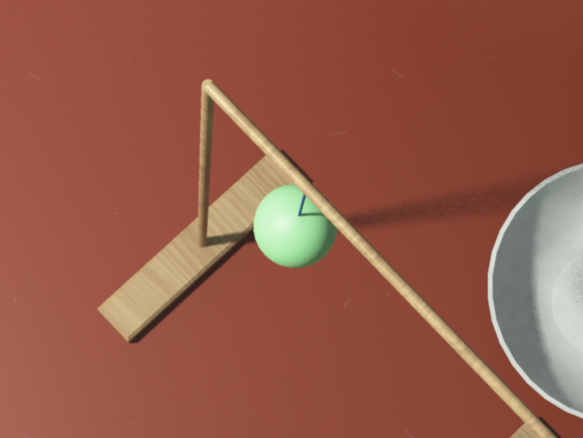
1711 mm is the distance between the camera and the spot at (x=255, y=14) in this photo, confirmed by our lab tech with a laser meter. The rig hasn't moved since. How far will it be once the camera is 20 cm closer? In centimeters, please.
It works out to 151.1 cm.

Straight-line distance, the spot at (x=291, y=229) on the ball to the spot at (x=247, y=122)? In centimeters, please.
I get 10.4 cm.

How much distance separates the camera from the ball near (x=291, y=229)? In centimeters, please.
123.6 cm.

